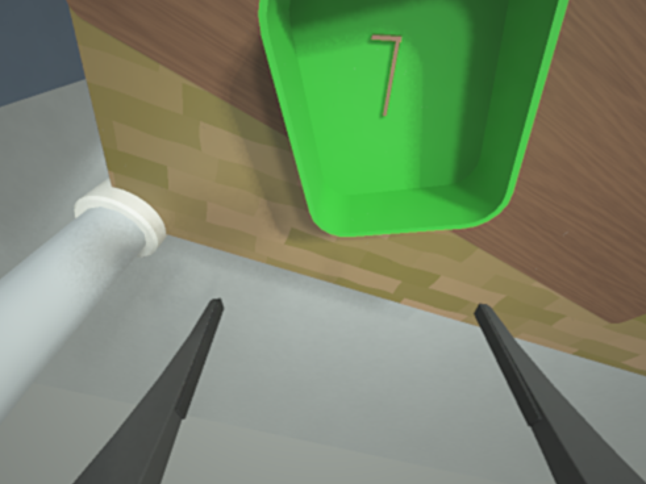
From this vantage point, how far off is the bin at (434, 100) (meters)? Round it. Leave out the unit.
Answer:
0.21
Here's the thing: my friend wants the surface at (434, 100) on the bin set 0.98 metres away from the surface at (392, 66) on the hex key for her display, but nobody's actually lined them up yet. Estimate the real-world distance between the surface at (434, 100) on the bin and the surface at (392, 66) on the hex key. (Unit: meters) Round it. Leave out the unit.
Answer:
0.04
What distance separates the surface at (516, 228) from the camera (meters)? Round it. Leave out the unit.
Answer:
0.28
